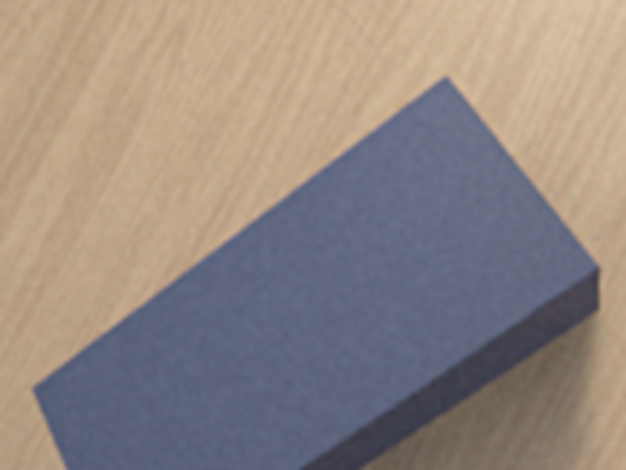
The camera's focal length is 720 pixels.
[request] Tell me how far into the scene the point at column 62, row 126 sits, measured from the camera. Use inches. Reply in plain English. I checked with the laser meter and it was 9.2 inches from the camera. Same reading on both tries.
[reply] The point at column 62, row 126 sits 9.2 inches from the camera.
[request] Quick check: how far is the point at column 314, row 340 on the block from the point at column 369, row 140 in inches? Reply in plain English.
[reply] The Euclidean distance from the point at column 314, row 340 on the block to the point at column 369, row 140 measures 1.7 inches.
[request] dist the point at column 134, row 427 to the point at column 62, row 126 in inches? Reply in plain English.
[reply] Measured point to point, the point at column 134, row 427 and the point at column 62, row 126 are 4.6 inches apart.
